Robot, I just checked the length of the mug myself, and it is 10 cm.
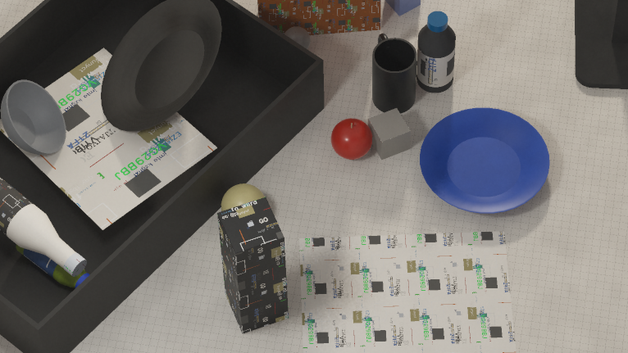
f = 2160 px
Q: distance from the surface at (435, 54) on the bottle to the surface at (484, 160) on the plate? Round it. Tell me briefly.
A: I get 16 cm.
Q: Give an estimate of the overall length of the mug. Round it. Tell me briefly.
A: It's 10 cm long.
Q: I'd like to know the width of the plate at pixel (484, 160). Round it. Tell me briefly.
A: 18 cm wide.
